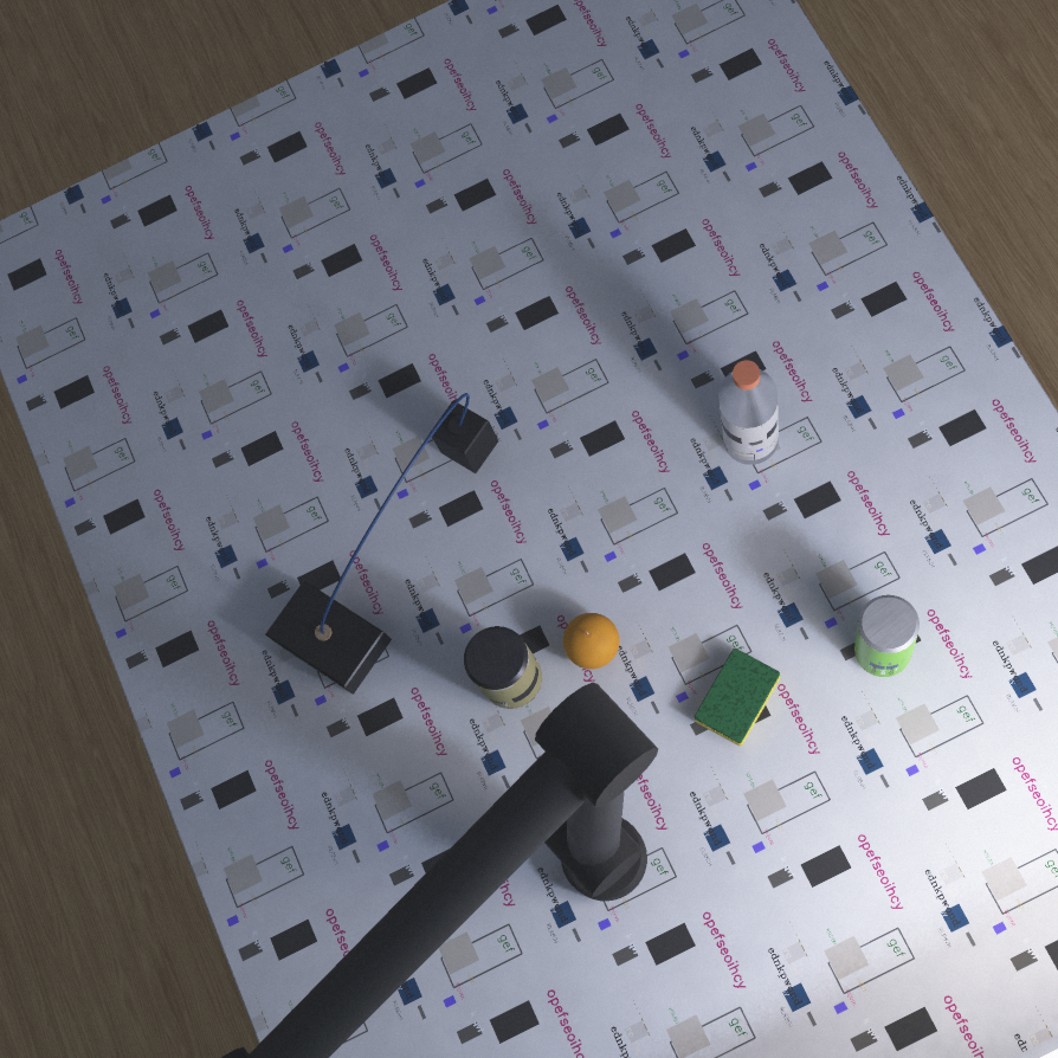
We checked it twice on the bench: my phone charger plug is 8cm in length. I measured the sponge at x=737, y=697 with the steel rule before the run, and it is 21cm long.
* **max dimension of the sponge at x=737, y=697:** 21cm.
